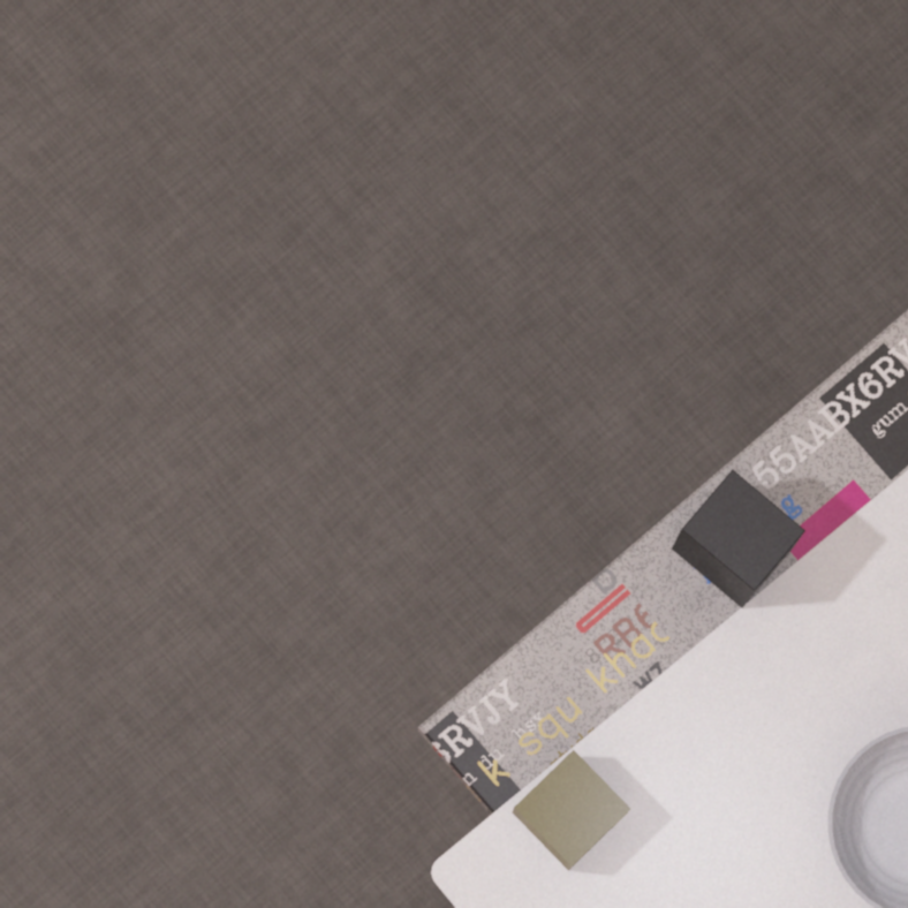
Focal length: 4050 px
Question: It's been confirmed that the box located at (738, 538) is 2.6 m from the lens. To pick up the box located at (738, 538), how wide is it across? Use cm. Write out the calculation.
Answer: Distance = 260.0 cm (as stated)
Edges: (699, 507), (774, 570)
Span in the image = √((774 - 699)² + (570 - 507)²) = 98 px
True span = distance · span in the image / focal length = 260.0 · 98 / 4050 = 6.3 cm
